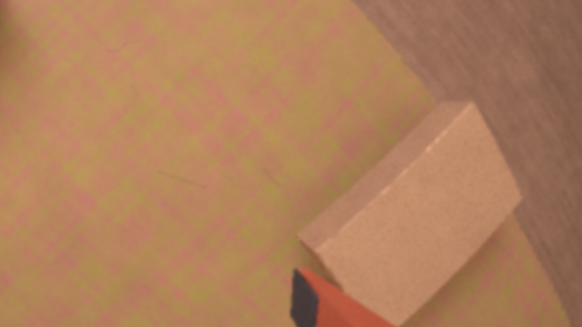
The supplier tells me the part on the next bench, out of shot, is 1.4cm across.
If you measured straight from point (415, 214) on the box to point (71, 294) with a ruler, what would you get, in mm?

roughly 135mm

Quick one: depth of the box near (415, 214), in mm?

roughly 160mm

